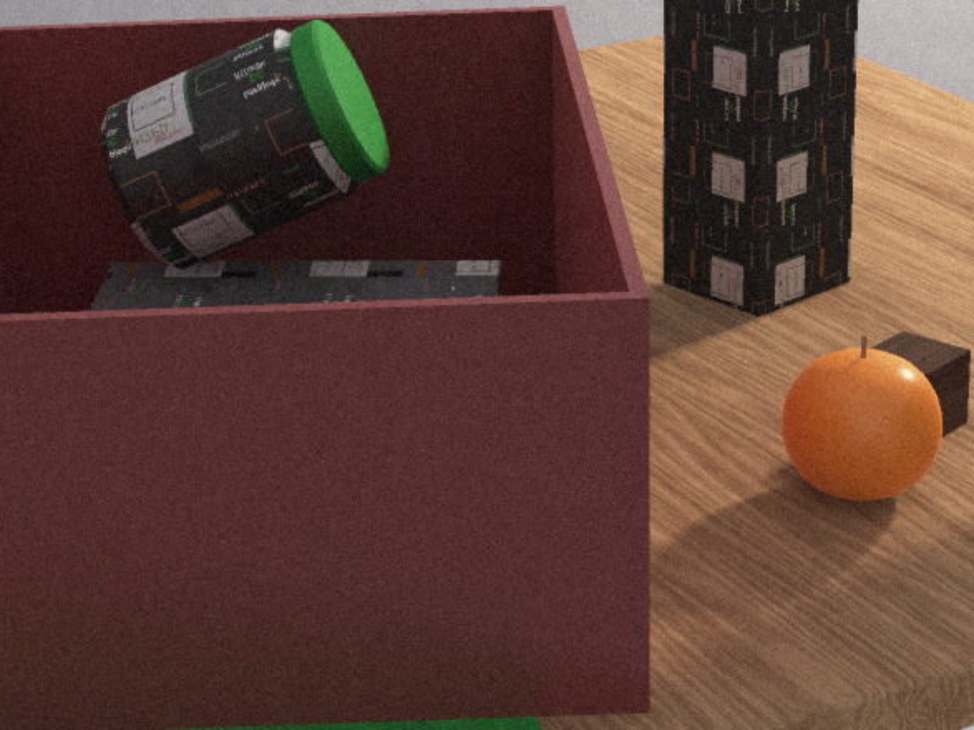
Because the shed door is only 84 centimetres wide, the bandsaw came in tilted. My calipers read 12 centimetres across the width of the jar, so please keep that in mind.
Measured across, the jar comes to 12 centimetres.
